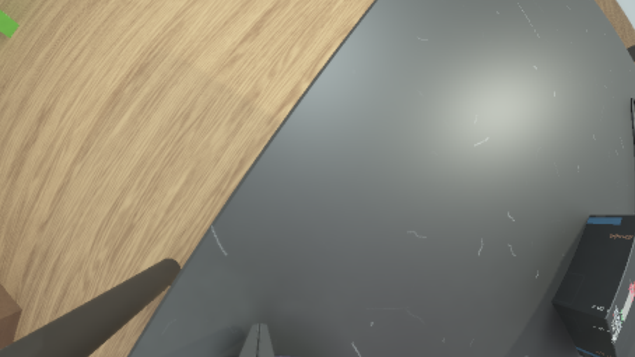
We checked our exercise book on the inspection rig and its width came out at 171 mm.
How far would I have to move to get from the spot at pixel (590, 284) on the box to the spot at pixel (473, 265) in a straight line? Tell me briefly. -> approx 119 mm
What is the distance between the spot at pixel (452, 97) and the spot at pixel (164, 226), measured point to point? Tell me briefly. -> Approximately 1044 mm.
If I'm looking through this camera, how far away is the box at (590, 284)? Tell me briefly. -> About 149 mm from the camera.
